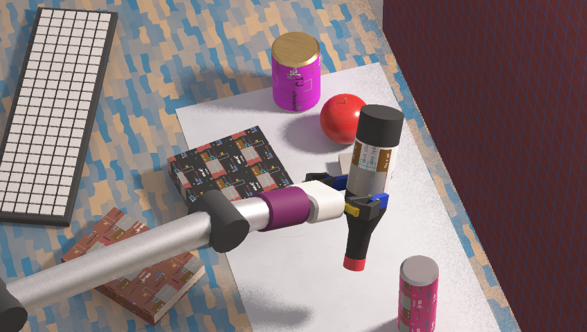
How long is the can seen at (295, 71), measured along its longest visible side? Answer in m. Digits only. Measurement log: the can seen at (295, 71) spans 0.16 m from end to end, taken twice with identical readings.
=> 0.16
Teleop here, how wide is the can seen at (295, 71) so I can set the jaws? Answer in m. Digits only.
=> 0.09
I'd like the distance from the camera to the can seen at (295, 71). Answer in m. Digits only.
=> 3.77
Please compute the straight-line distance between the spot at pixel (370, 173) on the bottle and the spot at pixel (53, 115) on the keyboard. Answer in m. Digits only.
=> 0.76
